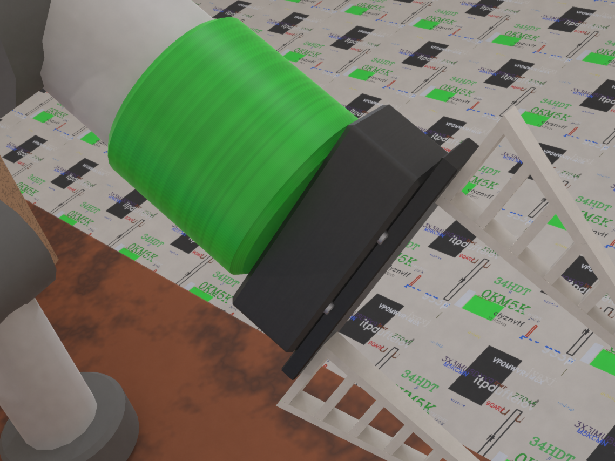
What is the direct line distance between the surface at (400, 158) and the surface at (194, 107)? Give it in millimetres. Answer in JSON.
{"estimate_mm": 65}
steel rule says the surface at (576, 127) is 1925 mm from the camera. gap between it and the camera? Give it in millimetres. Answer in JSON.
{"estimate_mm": 1925}
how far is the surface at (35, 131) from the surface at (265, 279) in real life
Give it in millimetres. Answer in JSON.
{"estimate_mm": 2341}
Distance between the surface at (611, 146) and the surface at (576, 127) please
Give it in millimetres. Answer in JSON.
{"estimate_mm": 98}
